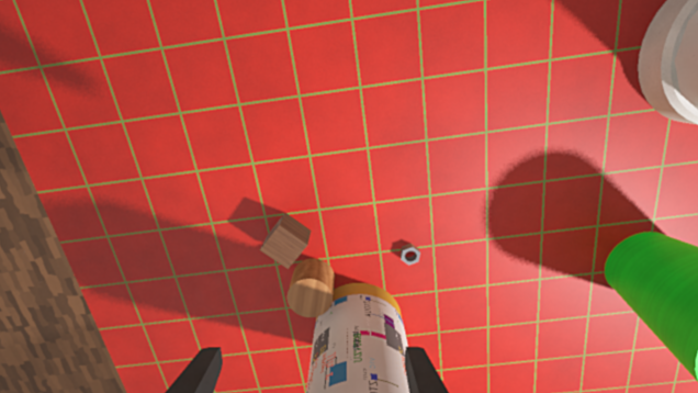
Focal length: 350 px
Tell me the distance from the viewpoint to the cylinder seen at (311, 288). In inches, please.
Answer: 9.5 inches
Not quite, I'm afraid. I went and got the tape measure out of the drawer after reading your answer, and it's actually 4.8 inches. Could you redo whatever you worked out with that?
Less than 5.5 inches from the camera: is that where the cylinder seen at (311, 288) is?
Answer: yes
